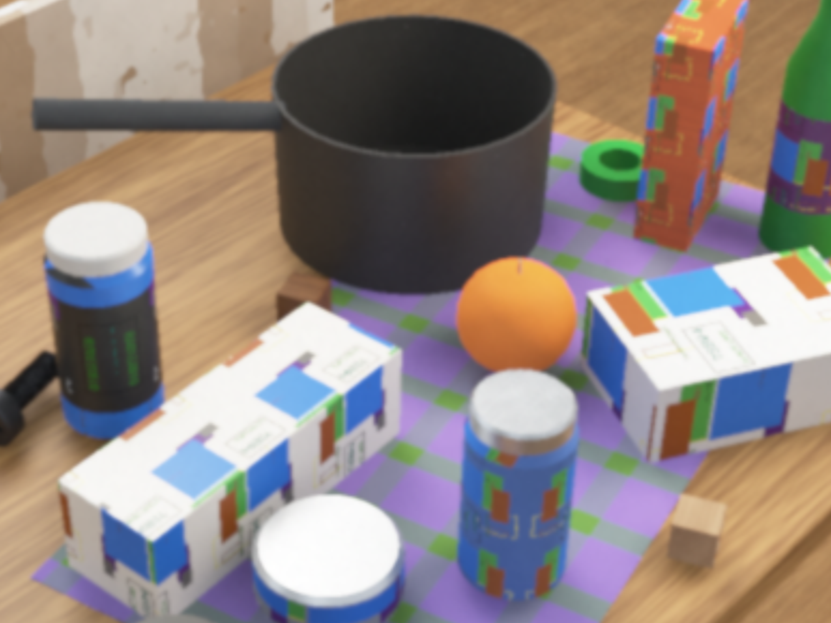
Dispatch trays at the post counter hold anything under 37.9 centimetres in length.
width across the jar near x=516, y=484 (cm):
5.8
